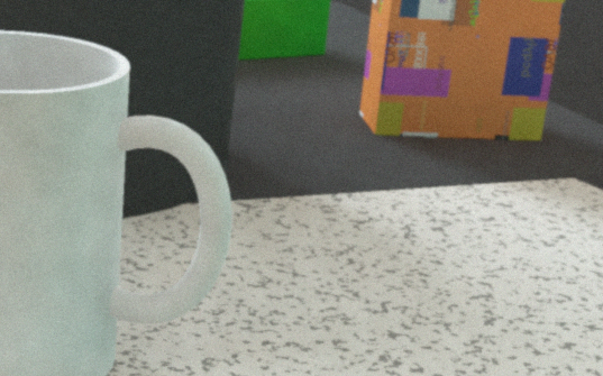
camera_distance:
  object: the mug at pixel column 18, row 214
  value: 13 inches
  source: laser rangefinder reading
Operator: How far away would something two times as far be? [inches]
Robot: That comes to 26 inches.
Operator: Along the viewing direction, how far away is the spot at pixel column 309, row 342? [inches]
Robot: Depth: 15.8 inches.
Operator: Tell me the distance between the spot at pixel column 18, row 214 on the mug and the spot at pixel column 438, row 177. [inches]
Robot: 10.4 inches
